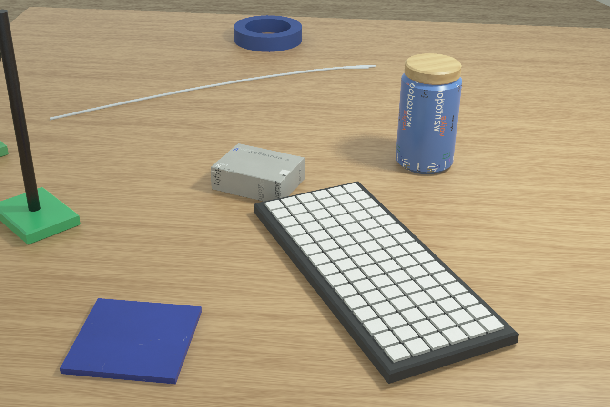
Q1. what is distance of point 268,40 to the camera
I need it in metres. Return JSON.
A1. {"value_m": 1.368}

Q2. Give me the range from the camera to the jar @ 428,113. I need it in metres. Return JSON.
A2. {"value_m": 0.976}

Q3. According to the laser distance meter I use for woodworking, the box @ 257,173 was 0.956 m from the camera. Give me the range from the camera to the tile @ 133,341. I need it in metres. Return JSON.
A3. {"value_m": 0.739}

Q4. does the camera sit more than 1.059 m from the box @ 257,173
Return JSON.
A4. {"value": false}

